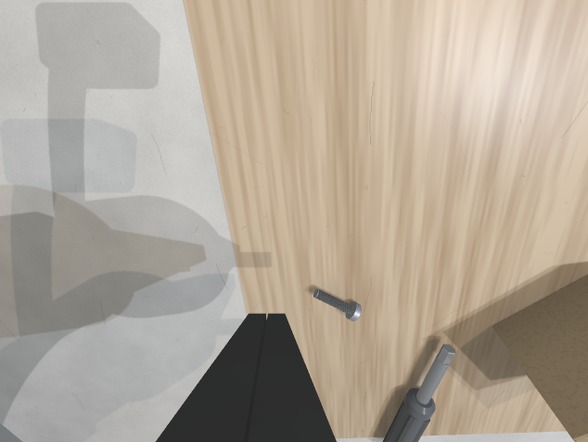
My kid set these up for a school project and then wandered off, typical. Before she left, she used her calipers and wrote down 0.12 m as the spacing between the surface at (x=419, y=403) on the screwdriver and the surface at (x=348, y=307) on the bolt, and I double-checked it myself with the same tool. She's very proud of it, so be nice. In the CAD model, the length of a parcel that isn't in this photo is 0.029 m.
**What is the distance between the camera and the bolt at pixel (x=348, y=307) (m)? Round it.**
Around 0.24 m.

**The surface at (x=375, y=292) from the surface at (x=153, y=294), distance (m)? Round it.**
Around 0.17 m.

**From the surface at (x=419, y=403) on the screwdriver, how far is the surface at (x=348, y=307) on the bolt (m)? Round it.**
0.12 m.

